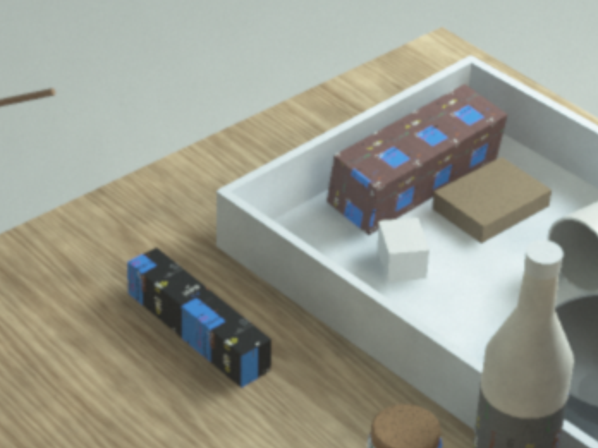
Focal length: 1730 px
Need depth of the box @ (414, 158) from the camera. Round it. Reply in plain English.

The depth of the box @ (414, 158) is 1.9 m.

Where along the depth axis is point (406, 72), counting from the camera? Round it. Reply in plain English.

The z-distance from the camera to point (406, 72) is 2.1 m.

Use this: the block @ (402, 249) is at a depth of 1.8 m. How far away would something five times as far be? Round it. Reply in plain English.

That would be 9 m.

